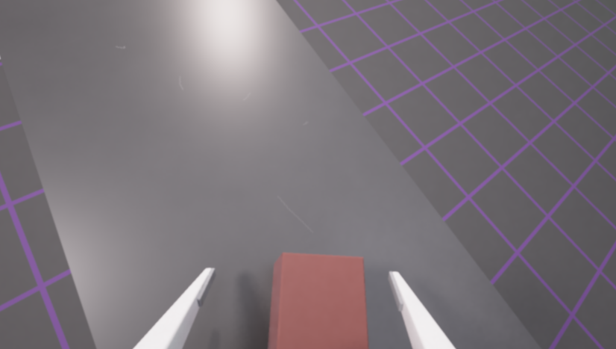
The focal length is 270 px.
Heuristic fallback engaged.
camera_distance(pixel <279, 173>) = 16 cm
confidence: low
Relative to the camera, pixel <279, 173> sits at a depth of 18.2 cm.
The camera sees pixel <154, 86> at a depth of 19 cm.
